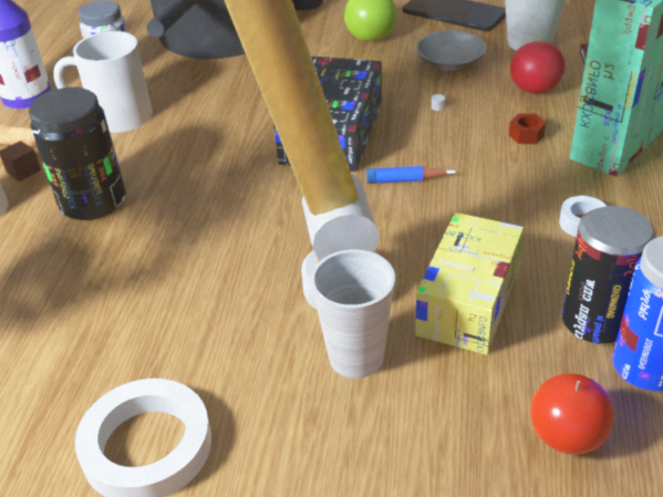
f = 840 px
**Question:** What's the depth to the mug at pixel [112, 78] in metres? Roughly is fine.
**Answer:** Approx. 1.07 meters

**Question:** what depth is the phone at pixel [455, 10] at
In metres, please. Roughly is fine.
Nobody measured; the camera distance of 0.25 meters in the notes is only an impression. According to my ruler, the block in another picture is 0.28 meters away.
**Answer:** Approx. 1.31 meters

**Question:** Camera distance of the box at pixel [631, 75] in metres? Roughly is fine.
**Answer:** Approx. 0.91 meters

